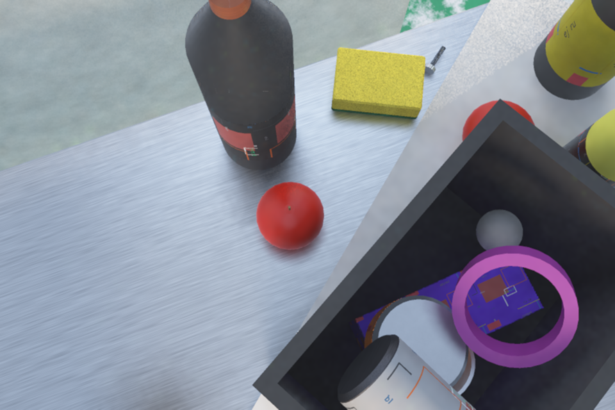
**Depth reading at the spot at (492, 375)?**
67.8 cm

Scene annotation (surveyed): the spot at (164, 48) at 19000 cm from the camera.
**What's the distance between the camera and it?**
That 19000 cm doesn't fit this picture. I'd estimate 107.5 cm.

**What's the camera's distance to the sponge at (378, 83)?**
72 cm

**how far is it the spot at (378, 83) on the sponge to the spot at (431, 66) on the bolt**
7.4 cm

